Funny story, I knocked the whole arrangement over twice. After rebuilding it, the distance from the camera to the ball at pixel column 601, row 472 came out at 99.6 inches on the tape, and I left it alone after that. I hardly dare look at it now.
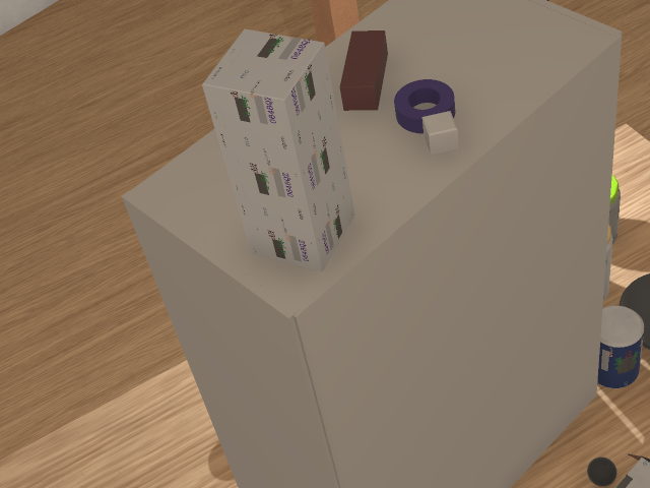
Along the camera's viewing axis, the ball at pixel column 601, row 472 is 99.6 inches out.
